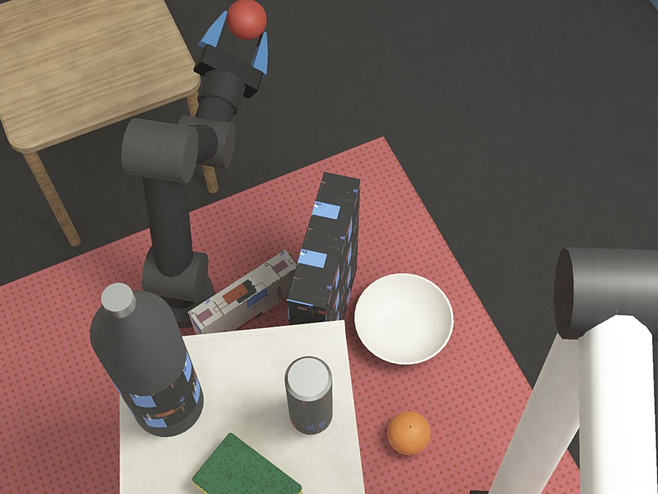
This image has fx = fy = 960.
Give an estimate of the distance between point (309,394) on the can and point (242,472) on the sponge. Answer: 14.5cm
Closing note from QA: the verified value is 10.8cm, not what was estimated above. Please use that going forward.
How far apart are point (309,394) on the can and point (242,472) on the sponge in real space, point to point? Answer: 10.8cm
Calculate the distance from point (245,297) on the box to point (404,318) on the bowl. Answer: 19.5cm
